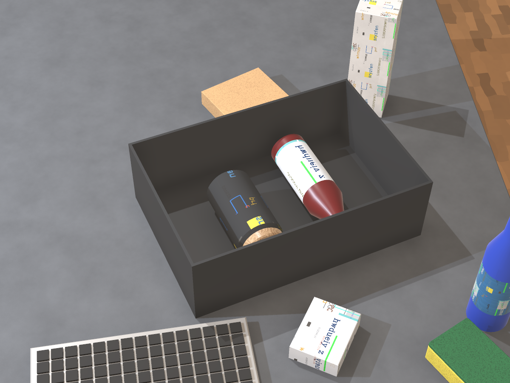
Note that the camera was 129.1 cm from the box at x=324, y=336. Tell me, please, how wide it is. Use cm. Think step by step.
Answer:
Depth = 129.1 cm (as stated)
Opposite edges: (300, 325), (349, 346)
Size in the image = √((349 - 300)² + (346 - 325)²) = 53 px
Focal length ≈ 840 px
True size = depth · size in the image / focal length = 129.1 · 53 / 840 = 8.1 cm
